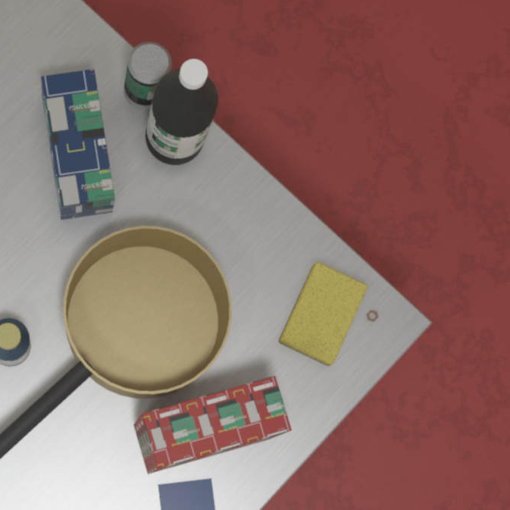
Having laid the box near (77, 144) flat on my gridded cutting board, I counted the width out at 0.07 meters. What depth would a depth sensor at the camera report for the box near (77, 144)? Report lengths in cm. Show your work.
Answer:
True size ≈ 7.0 cm (from the question)
Edges: (50, 148), (105, 139)
Size in the image = √((105 − 50)² + (148 − 139)²) = 56 px
Focal length ≈ 1620 px
Distance from the camera = focal length × true size ÷ size in the image = 1620 × 7.0 ÷ 56 = 202.5 cm
